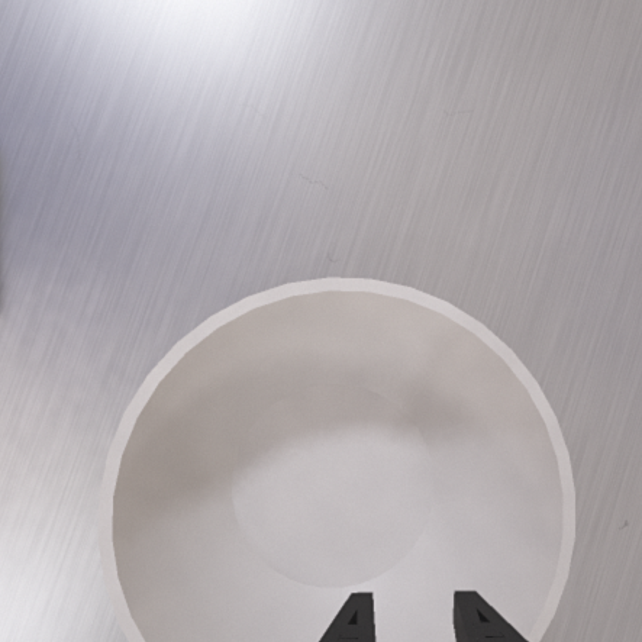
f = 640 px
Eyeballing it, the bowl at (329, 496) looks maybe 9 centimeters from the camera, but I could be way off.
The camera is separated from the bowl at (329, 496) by 18 centimeters.
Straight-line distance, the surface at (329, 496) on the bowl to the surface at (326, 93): 12 centimeters.
